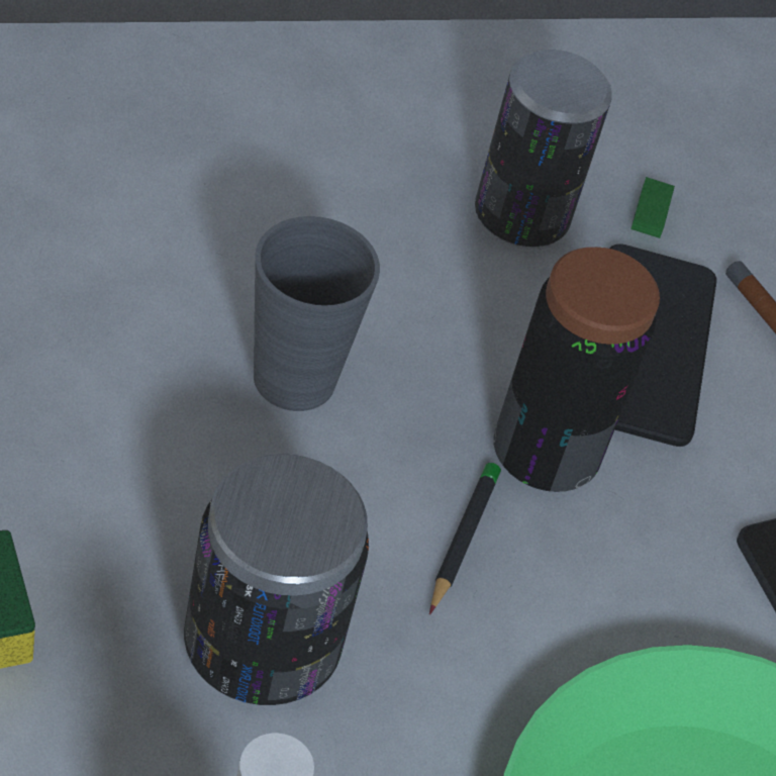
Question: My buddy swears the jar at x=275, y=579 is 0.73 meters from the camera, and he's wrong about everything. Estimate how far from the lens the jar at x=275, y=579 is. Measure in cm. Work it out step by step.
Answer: True span ~ 8.4 cm
Edge pixels: (194, 566), (357, 593)
Apparent span = sqrt((357 - 194)**2 + (593 - 566)**2) = 165 px
Focal length ~ 2080 px
Distance from the camera = focal length * true span / apparent span = 2080 * 8.4 / 165 = 105.9 cm
